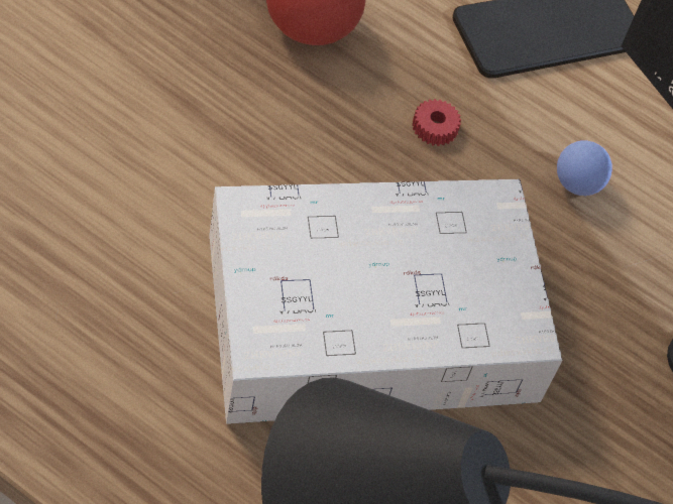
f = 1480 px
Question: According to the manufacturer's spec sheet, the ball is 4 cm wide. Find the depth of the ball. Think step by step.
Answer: Physical size = 4.0 cm (as stated)
Opposite edges: (557, 167), (611, 167)
Size in pixels = 611 − 557 = 54 px
Depth = focal length × physical size ÷ size in pixels = 1480 × 4.0 ÷ 54 = 109.6 cm
